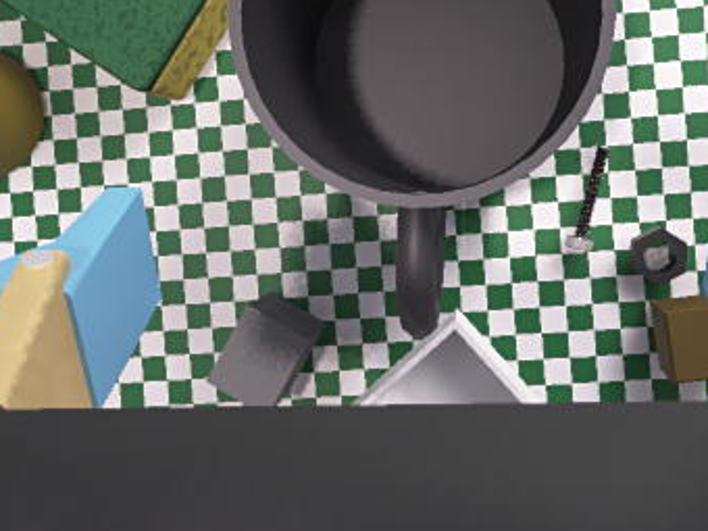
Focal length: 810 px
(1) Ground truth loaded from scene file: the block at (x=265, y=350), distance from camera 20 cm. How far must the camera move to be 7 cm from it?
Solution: 13 cm
